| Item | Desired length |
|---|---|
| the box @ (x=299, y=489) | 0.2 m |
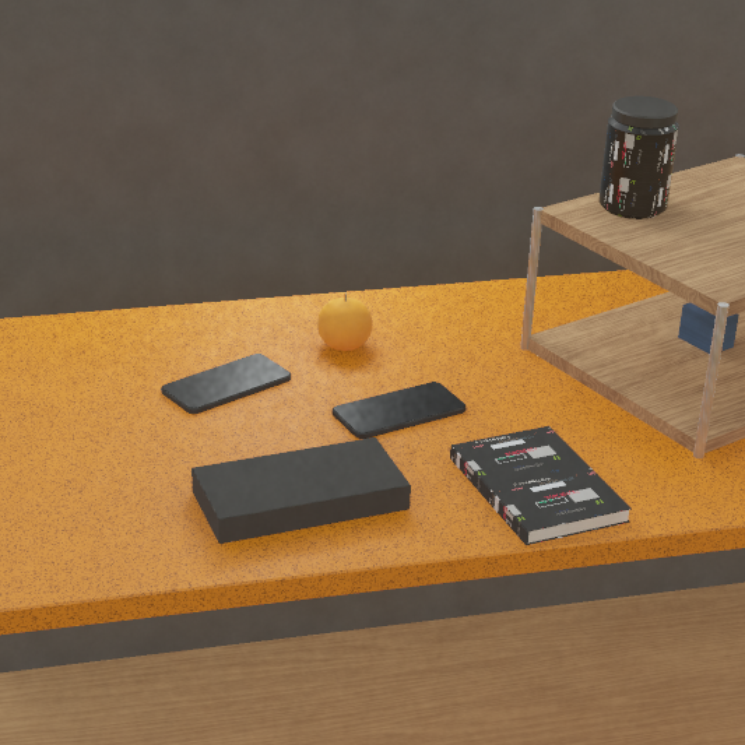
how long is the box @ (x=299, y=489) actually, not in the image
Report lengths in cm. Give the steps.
Distance: about 162.0 cm
Opposite edges: (200, 506), (401, 473)
Size in the image = sqrt((401 - 200)^2 + (506 - 473)^2) = 204 px
Focal length: about 1590 px
Real size = distance * size in the image / focal length = 162.0 * 204 / 1590 = 20.8 cm
